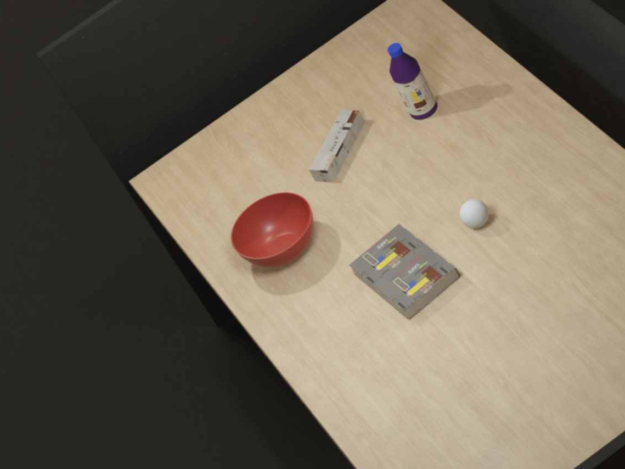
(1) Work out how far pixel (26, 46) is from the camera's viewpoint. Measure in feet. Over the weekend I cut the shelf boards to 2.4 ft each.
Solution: 19.1 ft
